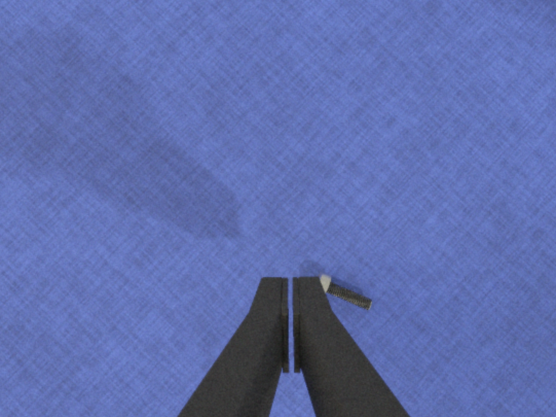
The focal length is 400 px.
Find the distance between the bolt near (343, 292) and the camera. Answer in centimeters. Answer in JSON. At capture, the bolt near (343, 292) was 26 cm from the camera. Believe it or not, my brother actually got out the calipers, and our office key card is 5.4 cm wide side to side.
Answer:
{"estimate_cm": 26}
